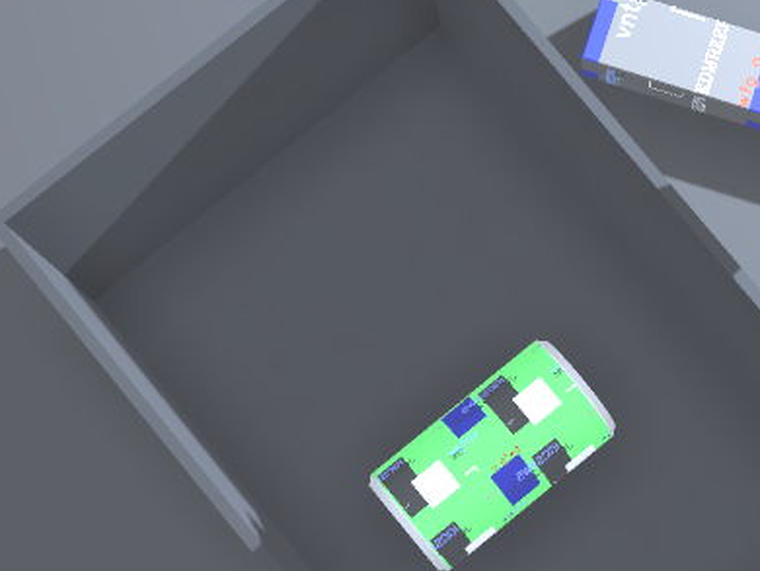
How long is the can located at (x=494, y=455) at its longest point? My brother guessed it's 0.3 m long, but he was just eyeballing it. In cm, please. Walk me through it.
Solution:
Distance ~ 135.1 cm
Endpoints: (403, 527), (582, 380)
Apparent size = sqrt((582 - 403)**2 + (527 - 380)**2) = 232 px
Focal length ~ 2580 px
Actual size = distance * apparent size / focal length = 135.1 * 232 / 2580 = 12.1 cm
